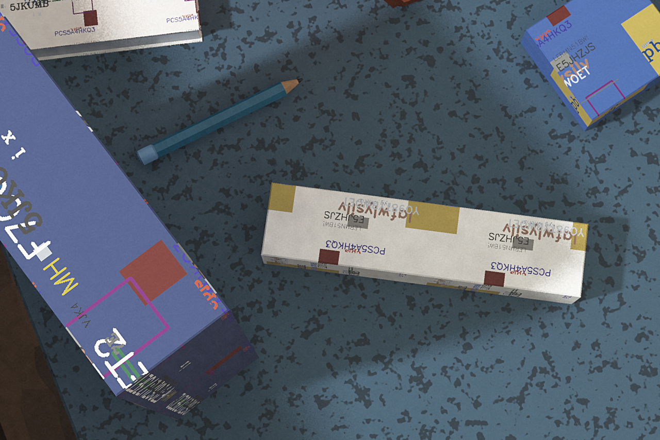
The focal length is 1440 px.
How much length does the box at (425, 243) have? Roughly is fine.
approximately 19 cm
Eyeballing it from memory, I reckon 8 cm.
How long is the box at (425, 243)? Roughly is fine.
approximately 19 cm
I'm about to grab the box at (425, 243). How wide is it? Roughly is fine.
approximately 5 cm
